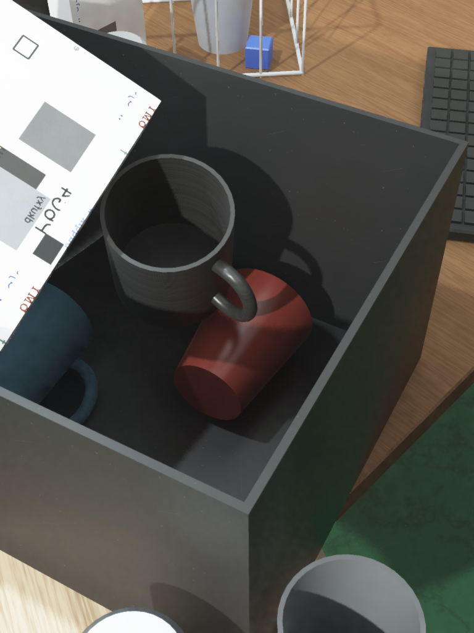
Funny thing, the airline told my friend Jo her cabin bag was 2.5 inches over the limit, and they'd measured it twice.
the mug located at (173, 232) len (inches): 5.1
